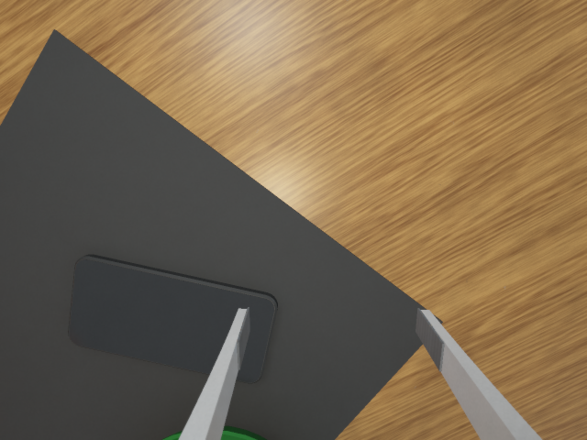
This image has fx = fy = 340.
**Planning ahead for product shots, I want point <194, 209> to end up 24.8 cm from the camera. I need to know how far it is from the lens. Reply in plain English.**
24.1 cm.

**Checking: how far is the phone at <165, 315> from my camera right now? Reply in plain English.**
Estimated at 24.7 cm.

